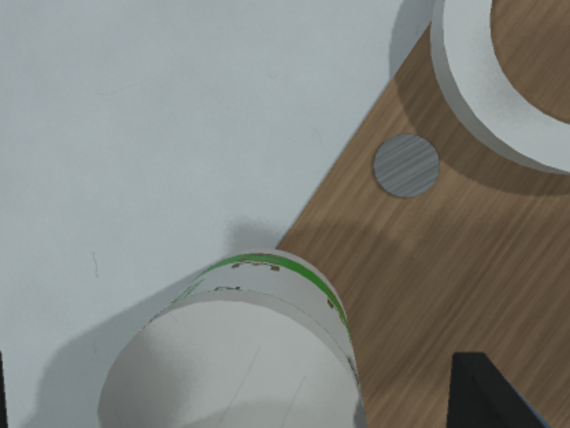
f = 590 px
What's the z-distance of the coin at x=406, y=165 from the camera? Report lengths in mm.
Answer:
237
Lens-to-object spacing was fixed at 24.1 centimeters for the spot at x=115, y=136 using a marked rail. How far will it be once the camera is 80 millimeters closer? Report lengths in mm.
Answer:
161
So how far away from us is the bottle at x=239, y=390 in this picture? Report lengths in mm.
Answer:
128
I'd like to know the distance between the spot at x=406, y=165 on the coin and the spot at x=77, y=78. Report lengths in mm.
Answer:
139
